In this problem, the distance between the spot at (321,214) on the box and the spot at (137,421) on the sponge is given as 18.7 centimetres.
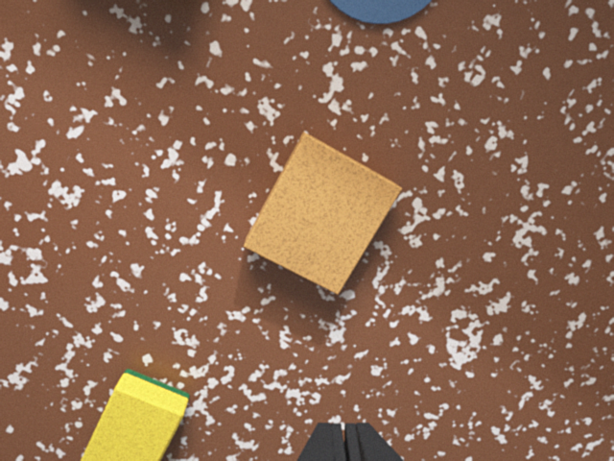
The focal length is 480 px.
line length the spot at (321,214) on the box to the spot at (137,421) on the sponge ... 18.7 centimetres
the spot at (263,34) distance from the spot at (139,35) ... 7.3 centimetres
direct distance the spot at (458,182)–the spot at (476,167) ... 1.5 centimetres
